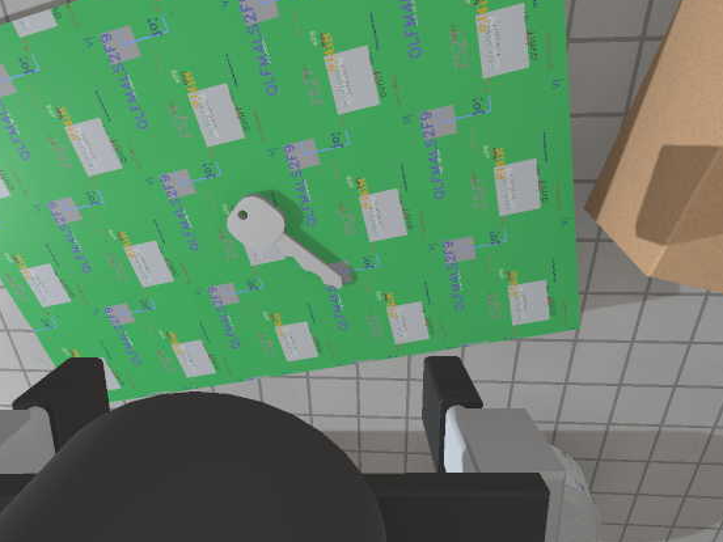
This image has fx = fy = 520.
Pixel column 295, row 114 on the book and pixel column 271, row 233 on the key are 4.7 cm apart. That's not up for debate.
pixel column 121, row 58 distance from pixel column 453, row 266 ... 14.6 cm
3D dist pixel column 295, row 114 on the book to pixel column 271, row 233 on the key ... 4.7 cm
